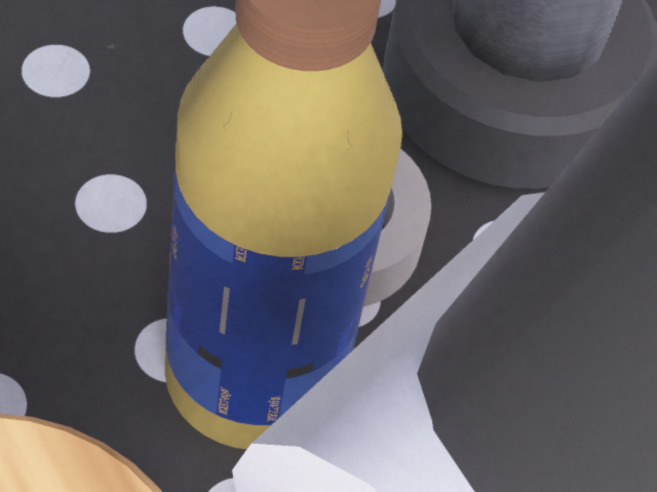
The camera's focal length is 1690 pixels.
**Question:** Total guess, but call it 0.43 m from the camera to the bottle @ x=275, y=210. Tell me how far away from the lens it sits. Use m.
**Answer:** The bottle @ x=275, y=210 is at a depth of 0.37 m.

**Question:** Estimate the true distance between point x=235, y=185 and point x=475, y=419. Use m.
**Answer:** A string stretched from point x=235, y=185 to point x=475, y=419 would measure 0.12 m.

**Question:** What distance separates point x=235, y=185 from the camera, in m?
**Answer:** The range from the camera to point x=235, y=185 is 0.37 m.

